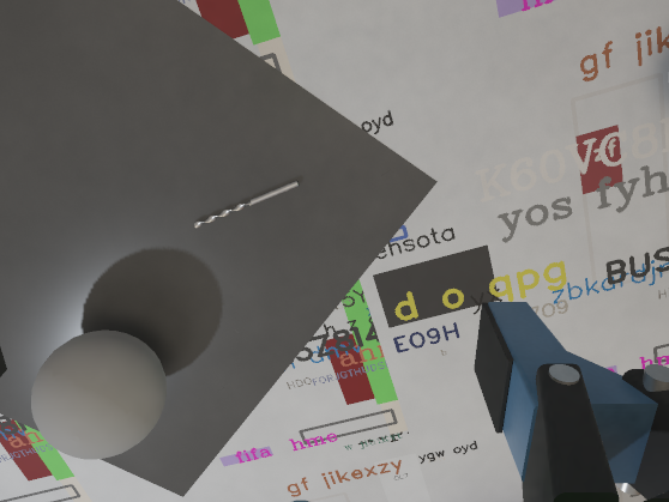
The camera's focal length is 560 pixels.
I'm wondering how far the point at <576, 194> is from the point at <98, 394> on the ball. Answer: I'd say 0.26 meters.
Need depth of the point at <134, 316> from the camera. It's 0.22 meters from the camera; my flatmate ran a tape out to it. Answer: The camera is 0.22 meters from the point at <134, 316>.
